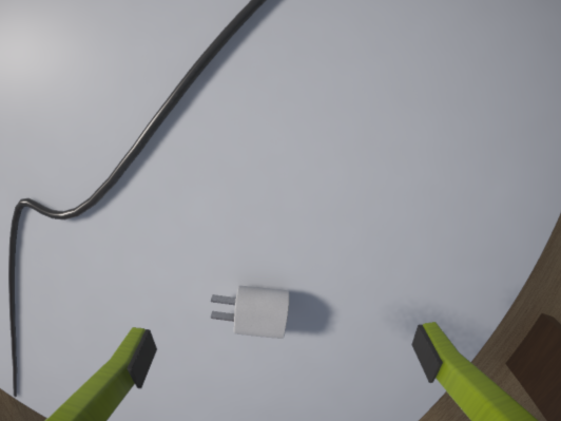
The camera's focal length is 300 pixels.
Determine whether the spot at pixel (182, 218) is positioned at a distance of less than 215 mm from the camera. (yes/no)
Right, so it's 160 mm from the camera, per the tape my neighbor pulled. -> yes
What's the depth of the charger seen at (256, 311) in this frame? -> 155 mm
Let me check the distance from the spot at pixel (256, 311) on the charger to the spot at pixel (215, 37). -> 143 mm
